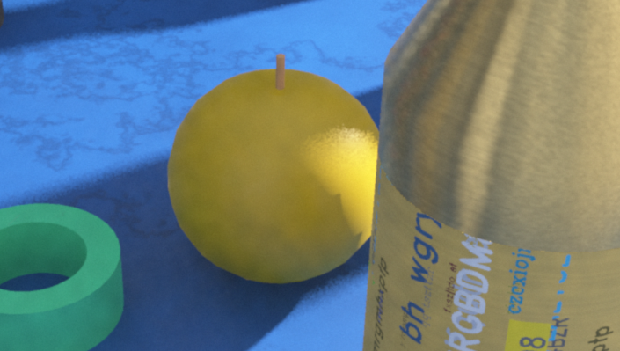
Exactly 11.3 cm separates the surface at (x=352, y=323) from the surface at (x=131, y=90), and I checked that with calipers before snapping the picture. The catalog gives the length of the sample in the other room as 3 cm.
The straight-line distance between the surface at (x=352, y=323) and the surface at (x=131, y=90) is 11.3 cm.
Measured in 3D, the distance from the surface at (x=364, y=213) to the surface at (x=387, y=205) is 8.2 cm.
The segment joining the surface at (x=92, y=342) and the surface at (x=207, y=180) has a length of 4.2 cm.
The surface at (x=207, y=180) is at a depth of 25.8 cm.
